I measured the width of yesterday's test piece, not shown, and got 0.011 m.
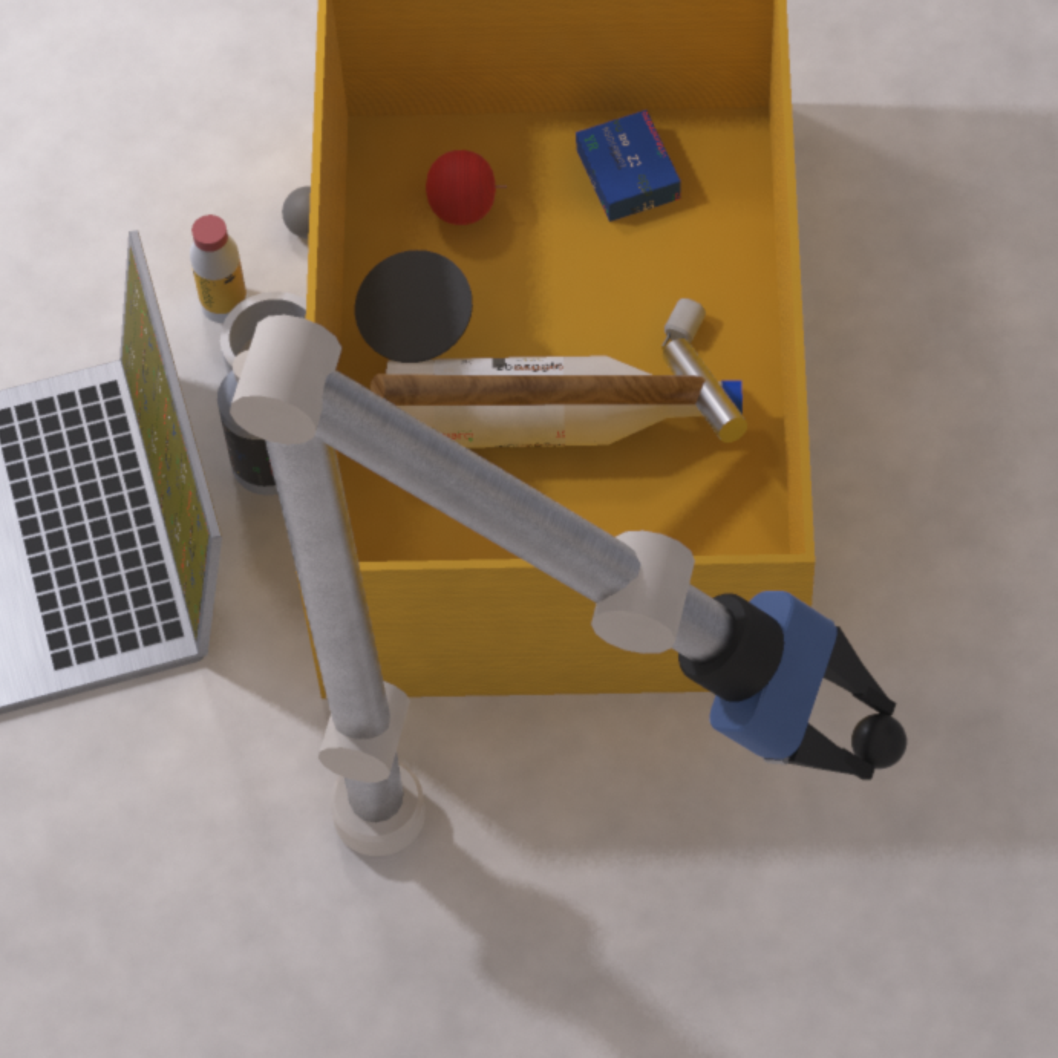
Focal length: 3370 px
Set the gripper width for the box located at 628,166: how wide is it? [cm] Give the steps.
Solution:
Distance from the camera ≈ 301.6 cm
Endpoints: (591, 182), (665, 148)
Size in the image = √((665 − 591)² + (182 − 148)²) = 81 px
Real size = distance from the camera × size in the image / focal length = 301.6 × 81 / 3370 = 7.2 cm
